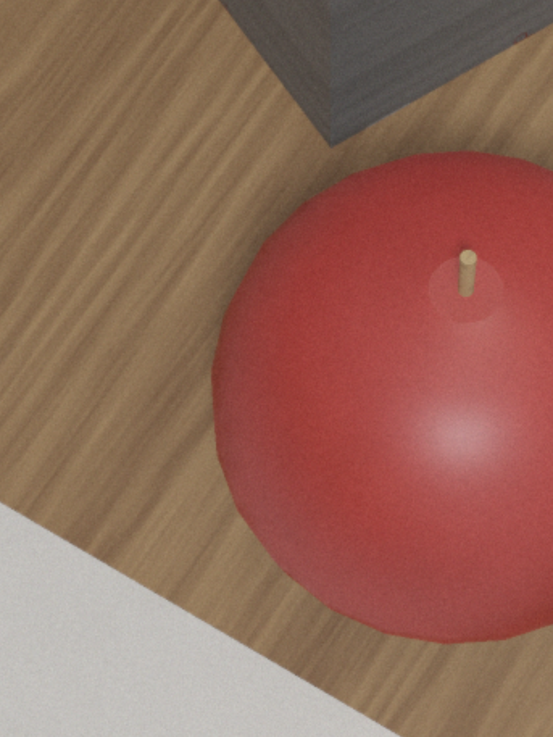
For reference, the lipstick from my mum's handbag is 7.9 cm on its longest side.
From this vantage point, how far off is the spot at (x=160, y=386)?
52.7 cm
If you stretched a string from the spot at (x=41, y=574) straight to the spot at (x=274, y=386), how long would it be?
7.5 cm
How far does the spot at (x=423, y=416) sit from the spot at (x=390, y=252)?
2.7 cm
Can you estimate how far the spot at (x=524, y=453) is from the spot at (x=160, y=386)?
10.1 cm
